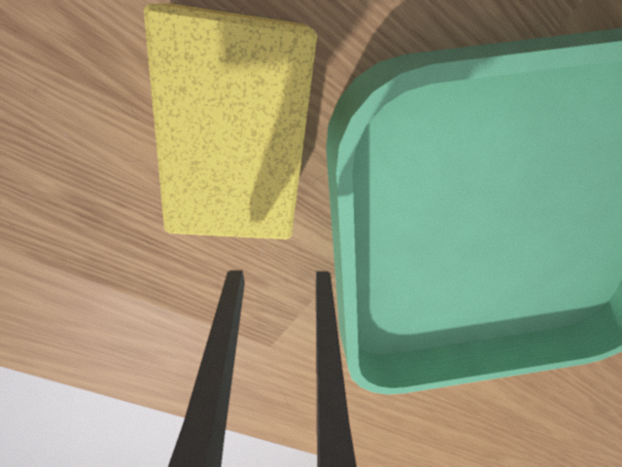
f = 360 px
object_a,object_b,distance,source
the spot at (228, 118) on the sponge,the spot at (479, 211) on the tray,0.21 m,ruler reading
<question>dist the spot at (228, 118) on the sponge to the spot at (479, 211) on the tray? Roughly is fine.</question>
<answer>0.21 m</answer>
